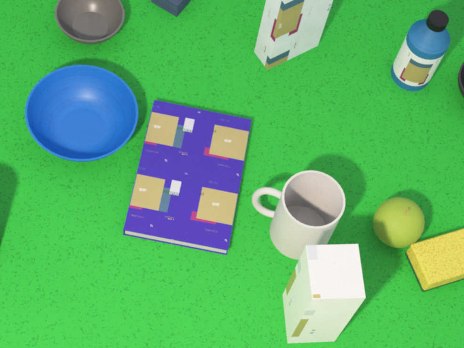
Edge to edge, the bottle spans 62 millimetres.
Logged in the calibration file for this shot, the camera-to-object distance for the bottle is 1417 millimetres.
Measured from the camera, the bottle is 1417 millimetres away.
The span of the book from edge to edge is 151 millimetres.
